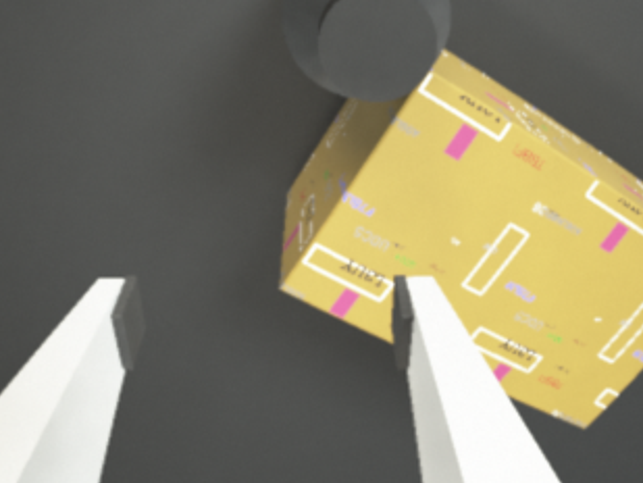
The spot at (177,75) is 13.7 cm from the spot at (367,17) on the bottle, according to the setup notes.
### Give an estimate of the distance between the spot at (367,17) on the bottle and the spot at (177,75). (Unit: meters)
0.137 m

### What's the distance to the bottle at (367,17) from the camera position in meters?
0.145 m

